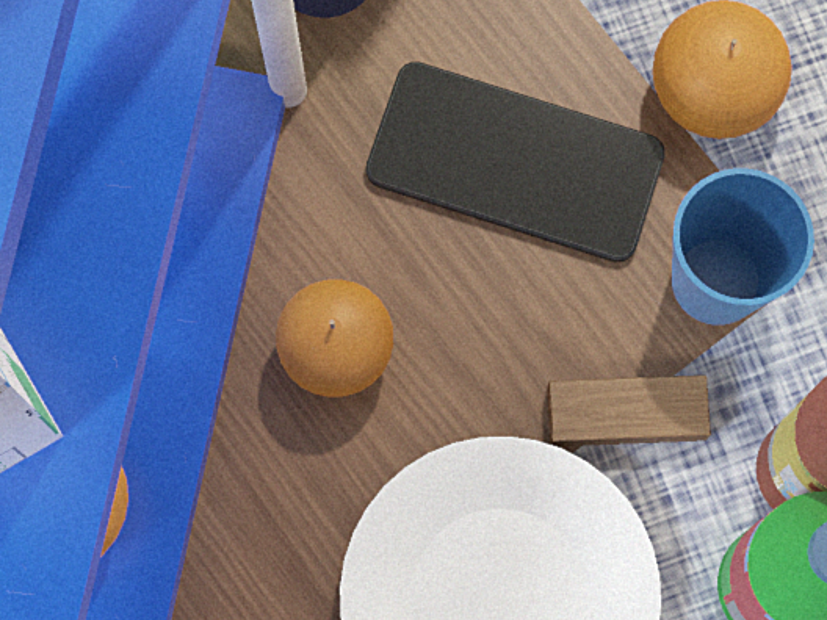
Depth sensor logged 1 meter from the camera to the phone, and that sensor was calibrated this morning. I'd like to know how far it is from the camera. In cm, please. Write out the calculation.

Distance from the camera = 100.0 cm, as given
There's nothing to calculate: the depth is 100.0 cm.
